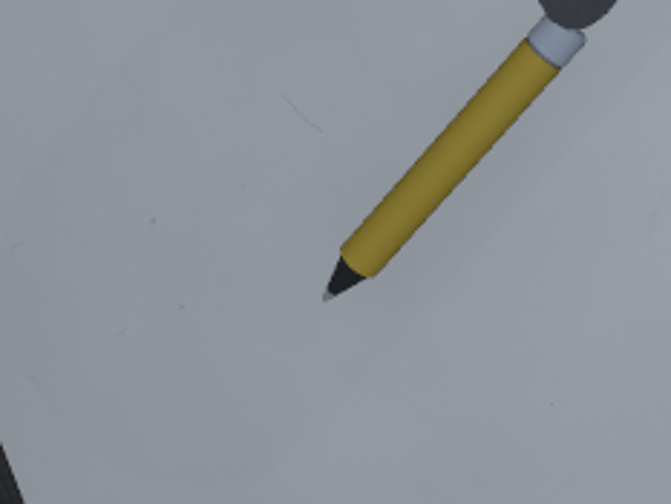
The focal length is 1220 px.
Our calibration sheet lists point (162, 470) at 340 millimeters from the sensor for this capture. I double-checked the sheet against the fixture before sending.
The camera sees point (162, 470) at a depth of 340 millimeters.
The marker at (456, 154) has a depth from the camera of 277 millimeters.
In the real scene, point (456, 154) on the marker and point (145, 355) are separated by 110 millimeters, point to point.
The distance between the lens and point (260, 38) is 303 millimeters.
